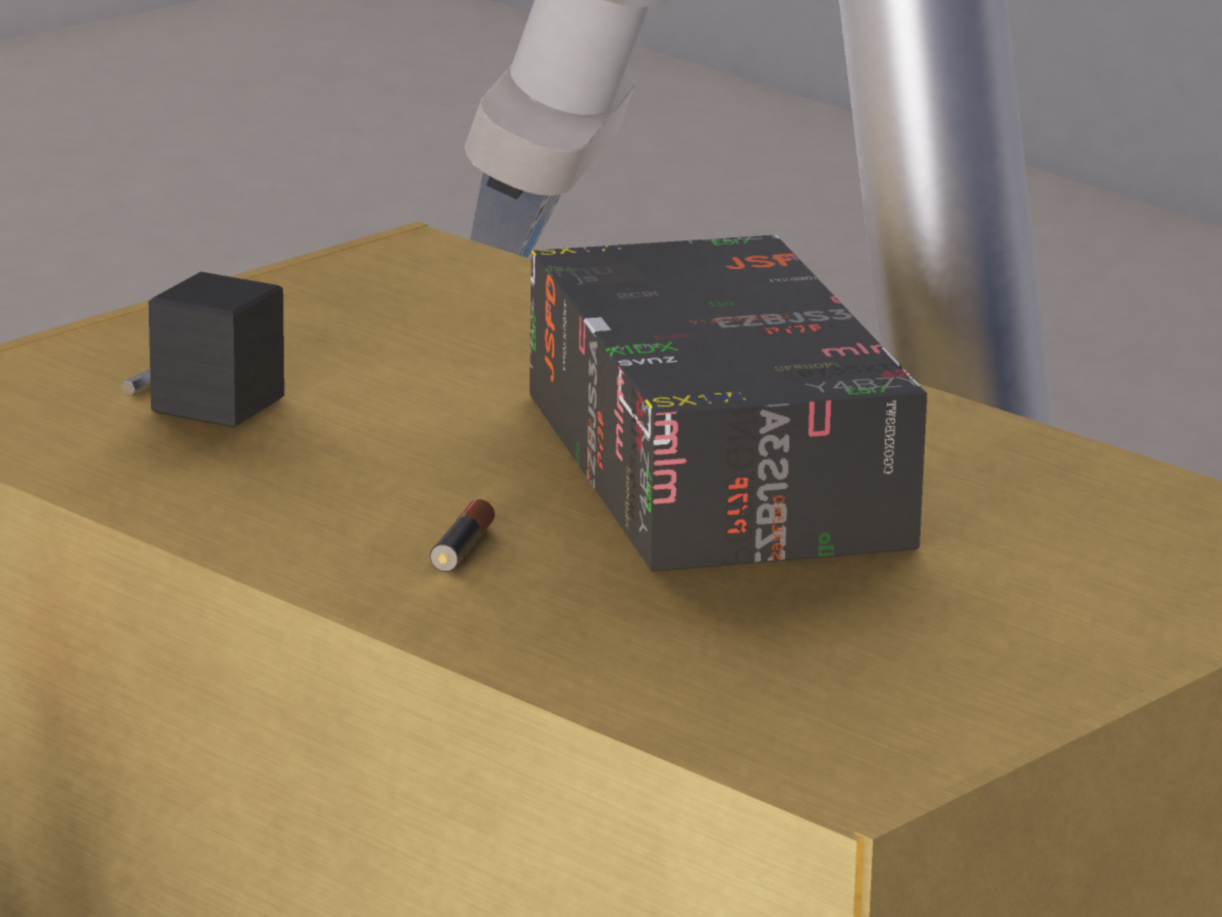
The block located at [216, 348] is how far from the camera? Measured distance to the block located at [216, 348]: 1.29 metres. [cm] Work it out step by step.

Depth = 129.0 cm, as given
So the depth is 129.0 cm.
